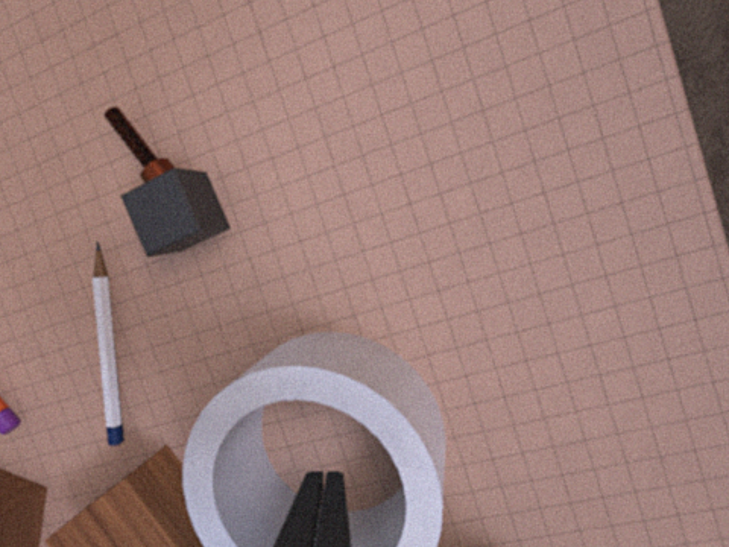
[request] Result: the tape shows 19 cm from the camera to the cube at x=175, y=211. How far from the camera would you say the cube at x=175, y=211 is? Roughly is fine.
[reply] 19 cm.
